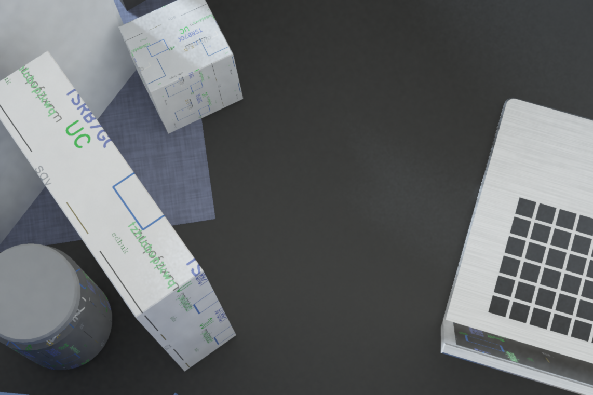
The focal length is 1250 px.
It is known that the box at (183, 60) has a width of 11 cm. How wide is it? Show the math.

True size = 11.0 cm, as given
Answer: 11.0 cm
